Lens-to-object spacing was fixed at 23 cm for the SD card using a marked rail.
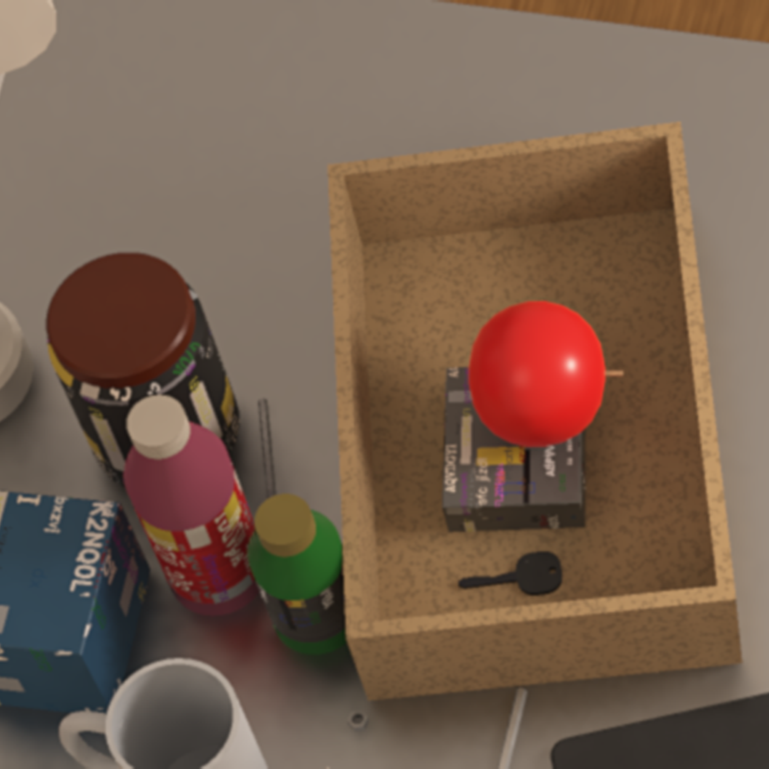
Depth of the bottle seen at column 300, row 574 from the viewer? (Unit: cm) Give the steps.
Real size ~ 4.7 cm
Opposite edges: (254, 576), (344, 572)
Size in the image = sqrt((344 - 254)**2 + (576 - 572)**2) = 90 px
Focal length ~ 3020 px
Depth = focal length * real size / size in the image = 3020 * 4.7 / 90 = 157.7 cm
